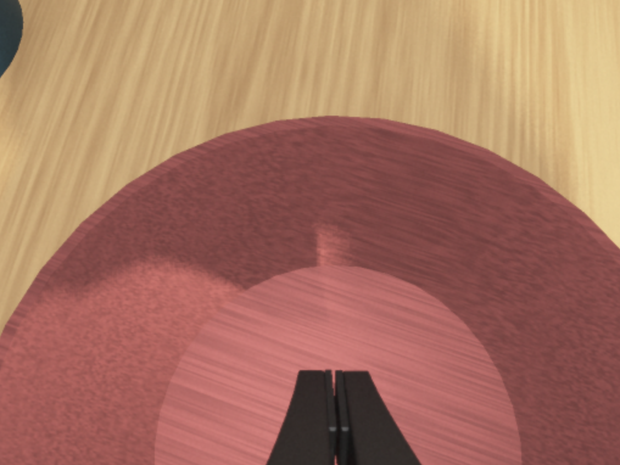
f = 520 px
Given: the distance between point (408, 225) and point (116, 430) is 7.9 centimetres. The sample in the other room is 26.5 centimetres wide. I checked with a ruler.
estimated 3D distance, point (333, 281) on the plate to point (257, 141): 3.8 centimetres
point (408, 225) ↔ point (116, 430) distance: 7.9 centimetres
